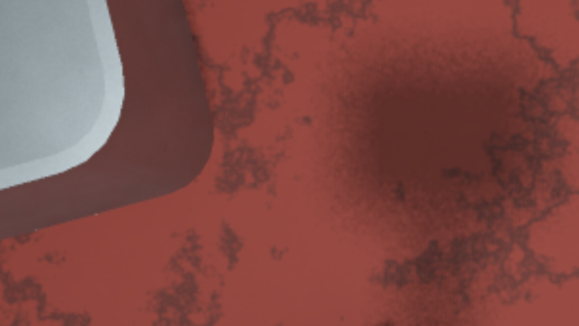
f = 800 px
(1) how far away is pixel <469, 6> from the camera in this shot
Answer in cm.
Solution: Its depth is about 21.9 cm.
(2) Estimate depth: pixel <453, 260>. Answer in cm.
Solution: The depth is 21.2 cm.
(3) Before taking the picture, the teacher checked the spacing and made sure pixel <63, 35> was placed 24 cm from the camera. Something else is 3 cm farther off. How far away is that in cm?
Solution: That comes to 27 cm.
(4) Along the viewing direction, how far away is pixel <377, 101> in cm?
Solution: That's 22.5 cm.
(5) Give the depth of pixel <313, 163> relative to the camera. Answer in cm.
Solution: The camera is 22.6 cm from pixel <313, 163>.
